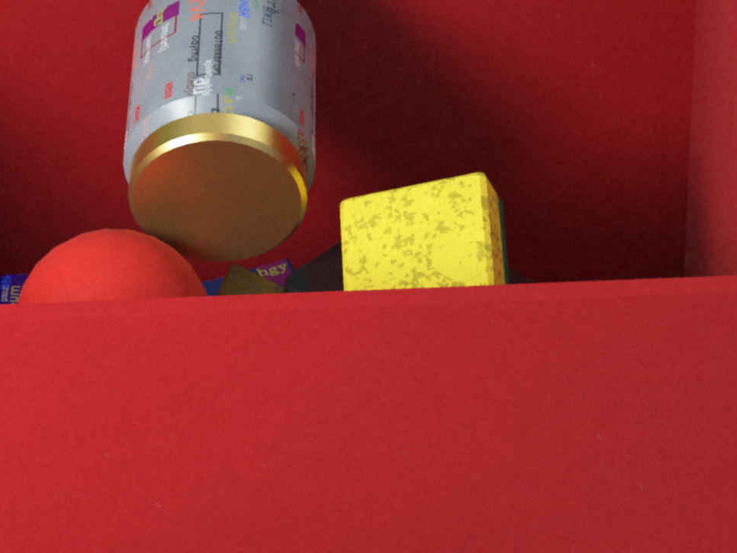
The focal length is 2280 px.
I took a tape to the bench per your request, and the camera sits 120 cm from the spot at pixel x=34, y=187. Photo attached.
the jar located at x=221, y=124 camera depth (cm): 97.3
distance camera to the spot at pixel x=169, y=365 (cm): 88.3
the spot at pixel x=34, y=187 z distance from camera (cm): 120
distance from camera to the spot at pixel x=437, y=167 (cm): 118.9
